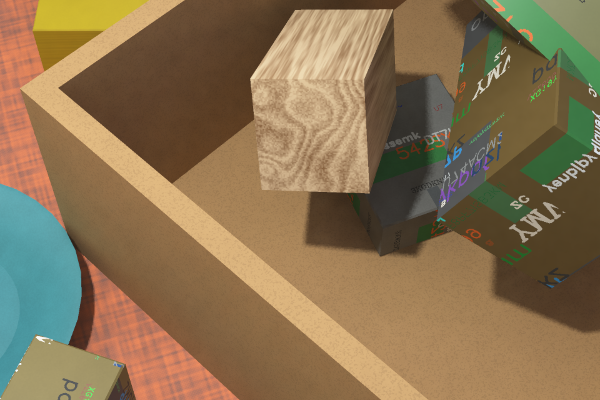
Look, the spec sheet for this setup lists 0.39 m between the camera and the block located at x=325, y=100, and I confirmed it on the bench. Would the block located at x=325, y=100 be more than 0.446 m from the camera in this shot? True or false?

false

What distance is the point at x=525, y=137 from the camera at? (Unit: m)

The camera is 0.357 m from the point at x=525, y=137.

